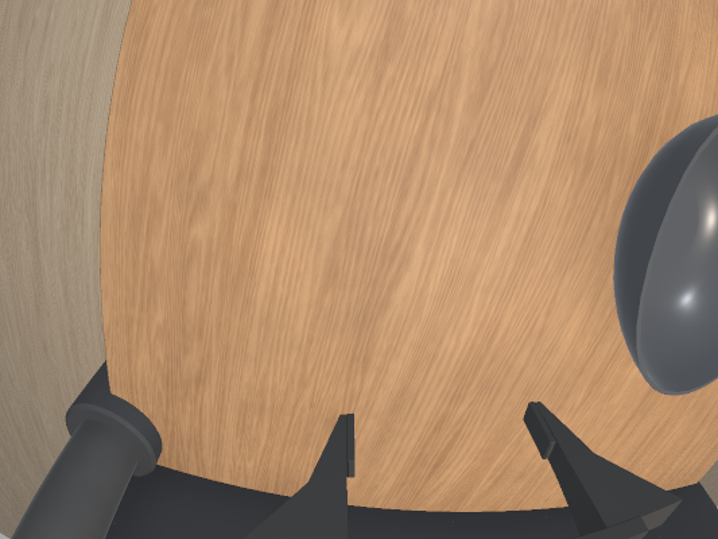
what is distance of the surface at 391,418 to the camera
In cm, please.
27.1 cm from the camera.
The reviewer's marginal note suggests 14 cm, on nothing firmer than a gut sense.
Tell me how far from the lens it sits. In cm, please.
Its depth is about 27.1 cm.
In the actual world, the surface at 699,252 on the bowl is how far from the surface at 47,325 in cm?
Estimated: 175.5 cm.
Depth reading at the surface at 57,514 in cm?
I'd say 15.8 cm.
